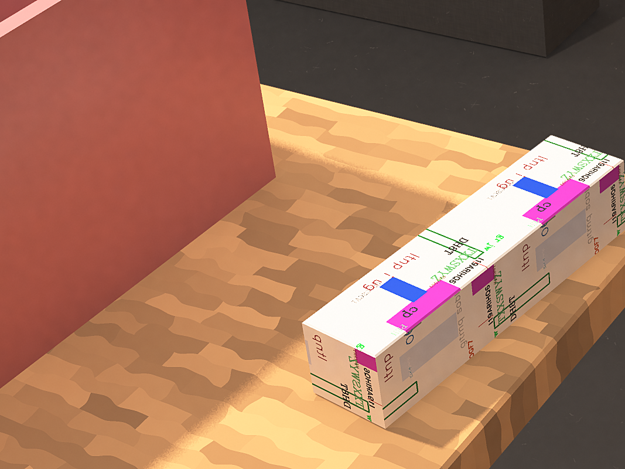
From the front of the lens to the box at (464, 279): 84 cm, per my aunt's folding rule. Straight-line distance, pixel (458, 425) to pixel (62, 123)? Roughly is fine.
24 cm
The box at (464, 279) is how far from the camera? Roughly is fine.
84 cm
